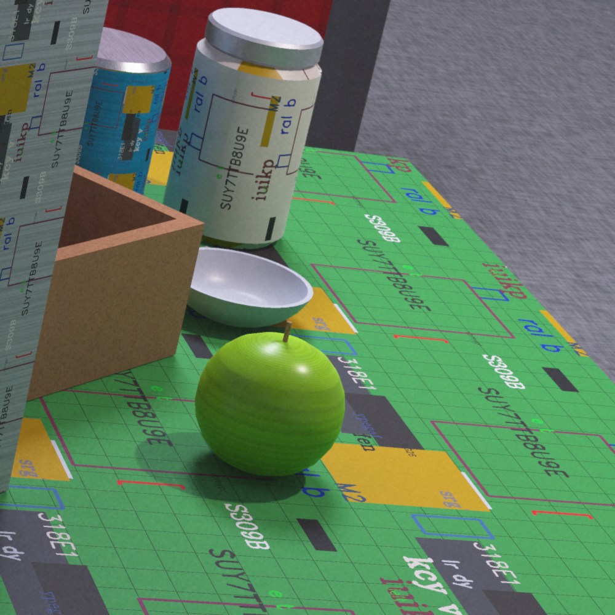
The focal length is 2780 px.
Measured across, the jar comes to 7 centimeters.
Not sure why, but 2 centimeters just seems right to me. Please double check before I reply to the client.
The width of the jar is 7 centimeters.
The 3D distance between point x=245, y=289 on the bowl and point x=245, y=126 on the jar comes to 11 centimeters.
